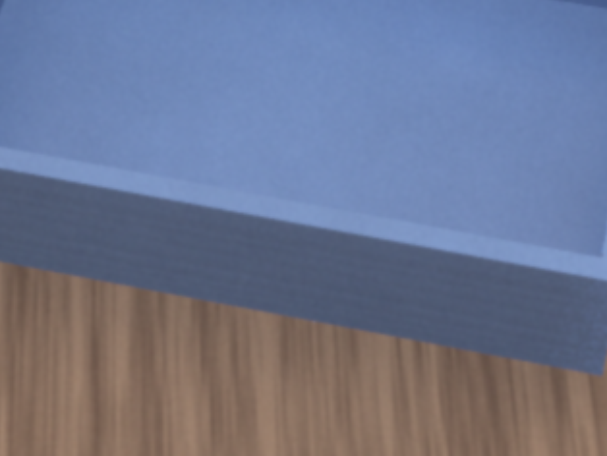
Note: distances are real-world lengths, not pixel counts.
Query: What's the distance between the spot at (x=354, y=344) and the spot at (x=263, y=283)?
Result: 1.9 centimeters
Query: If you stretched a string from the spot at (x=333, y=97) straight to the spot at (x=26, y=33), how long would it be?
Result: 5.7 centimeters
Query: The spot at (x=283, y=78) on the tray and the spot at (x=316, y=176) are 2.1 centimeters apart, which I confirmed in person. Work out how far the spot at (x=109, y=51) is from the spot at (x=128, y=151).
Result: 2.1 centimeters
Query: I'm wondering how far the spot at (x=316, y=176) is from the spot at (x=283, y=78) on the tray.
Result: 2.1 centimeters
